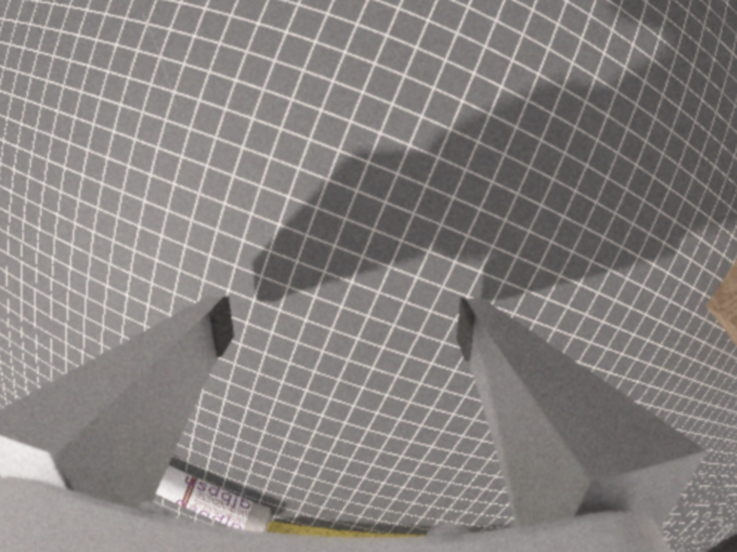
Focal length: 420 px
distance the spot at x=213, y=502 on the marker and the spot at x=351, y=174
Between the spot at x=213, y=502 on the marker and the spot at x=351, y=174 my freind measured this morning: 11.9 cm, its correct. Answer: According to the information above, 11.9 cm.
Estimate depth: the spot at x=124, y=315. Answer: That's 10.9 cm.
